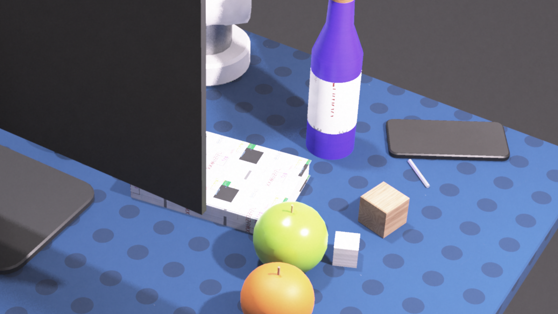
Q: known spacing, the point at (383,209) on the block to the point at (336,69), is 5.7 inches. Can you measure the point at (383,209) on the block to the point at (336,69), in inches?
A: 5.7 inches
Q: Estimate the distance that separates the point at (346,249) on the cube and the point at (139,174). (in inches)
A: About 8.3 inches
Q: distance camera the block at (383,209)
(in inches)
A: About 43.4 inches
